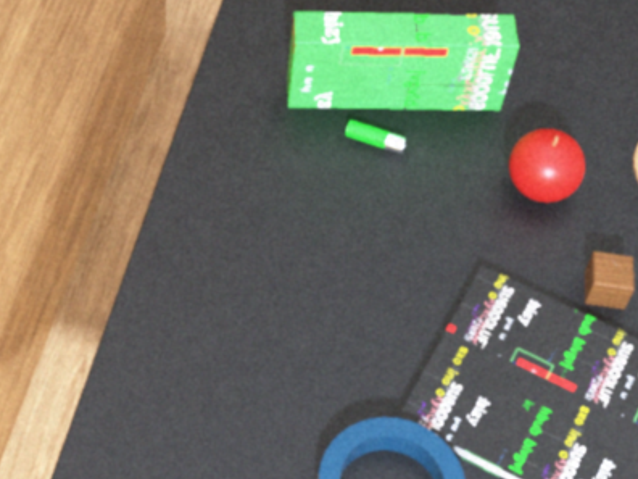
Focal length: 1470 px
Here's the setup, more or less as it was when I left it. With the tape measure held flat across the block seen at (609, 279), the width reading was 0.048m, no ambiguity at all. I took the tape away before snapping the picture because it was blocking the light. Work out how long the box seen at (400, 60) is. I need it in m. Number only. 0.257
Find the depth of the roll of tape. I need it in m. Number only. 1.48
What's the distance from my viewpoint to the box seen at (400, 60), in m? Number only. 1.688
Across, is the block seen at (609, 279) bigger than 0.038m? Yep.
